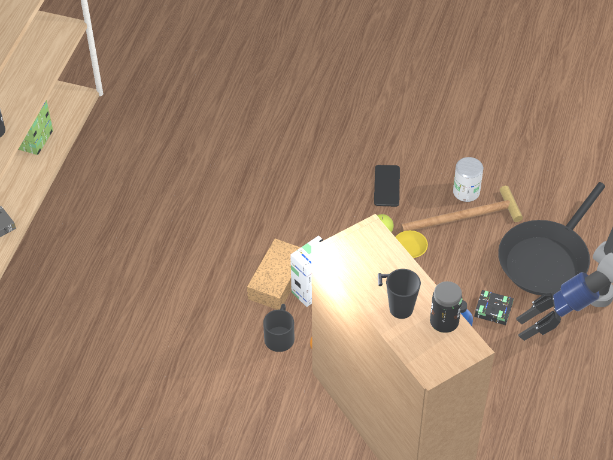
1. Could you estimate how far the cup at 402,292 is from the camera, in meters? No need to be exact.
About 3.1 m
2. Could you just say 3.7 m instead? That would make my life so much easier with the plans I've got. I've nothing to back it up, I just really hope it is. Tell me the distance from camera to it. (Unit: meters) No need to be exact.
About 3.1 m
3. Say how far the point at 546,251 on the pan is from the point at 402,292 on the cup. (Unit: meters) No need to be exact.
About 0.9 m
